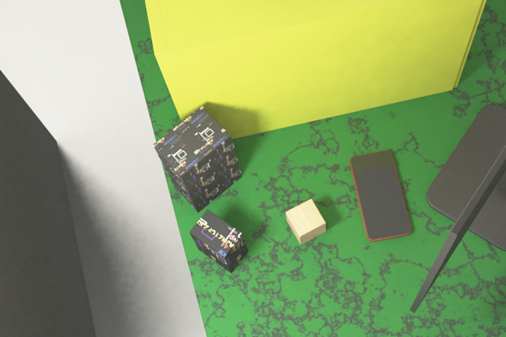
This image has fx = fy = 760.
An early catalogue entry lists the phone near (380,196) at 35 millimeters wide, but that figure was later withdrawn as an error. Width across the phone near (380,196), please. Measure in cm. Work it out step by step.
Depth ≈ 123.8 cm
Edges: (358, 201), (401, 190)
Size in pixels = √((401 − 358)² + (201 − 190)²) = 44 px
Actual size = depth × size in pixels / focal length = 123.8 × 44 / 760 = 7.2 cm
